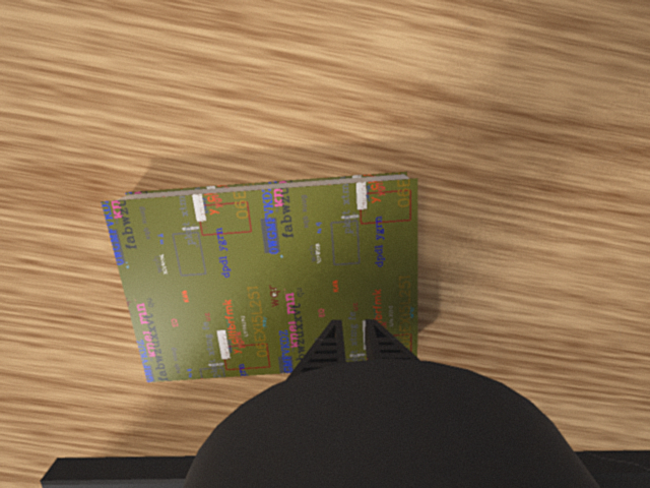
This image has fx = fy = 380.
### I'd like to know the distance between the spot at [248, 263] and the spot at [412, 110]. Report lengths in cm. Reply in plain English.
About 13.1 centimeters.

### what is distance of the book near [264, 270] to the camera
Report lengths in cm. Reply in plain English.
It's roughly 22.4 centimeters from the lens.

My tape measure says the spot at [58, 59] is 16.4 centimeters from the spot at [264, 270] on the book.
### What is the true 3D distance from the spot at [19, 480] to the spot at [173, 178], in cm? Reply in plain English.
It comes to 28.5 centimeters.

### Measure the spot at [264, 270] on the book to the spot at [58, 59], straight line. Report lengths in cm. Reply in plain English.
That's given as 16.4 centimeters.

